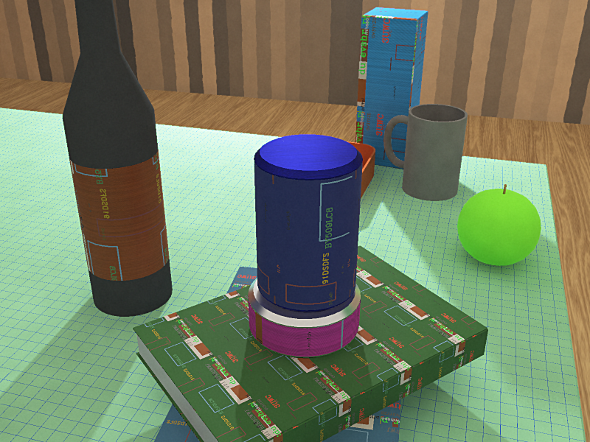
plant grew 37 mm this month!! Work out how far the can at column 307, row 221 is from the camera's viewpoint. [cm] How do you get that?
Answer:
Physical span ≈ 12.6 cm
Opposite edges: (308, 134), (308, 311)
Span in pixels = 311 - 134 = 177 px
Focal length ≈ 650 px
Distance from the camera = focal length * physical span / span in pixels = 650 * 12.6 / 177 = 46.3 cm
